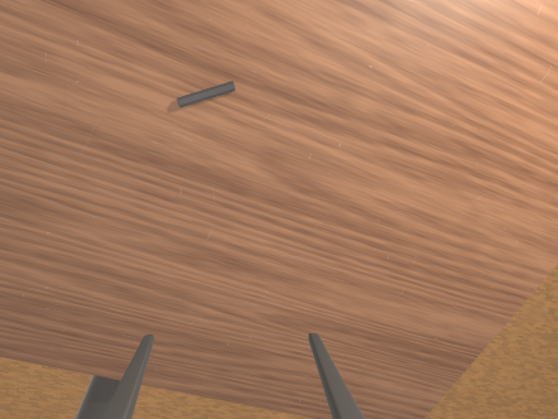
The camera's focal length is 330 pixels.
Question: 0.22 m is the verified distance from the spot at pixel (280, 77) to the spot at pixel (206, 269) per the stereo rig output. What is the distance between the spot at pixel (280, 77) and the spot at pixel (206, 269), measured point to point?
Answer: 0.22 m

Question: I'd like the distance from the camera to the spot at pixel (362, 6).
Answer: 0.34 m

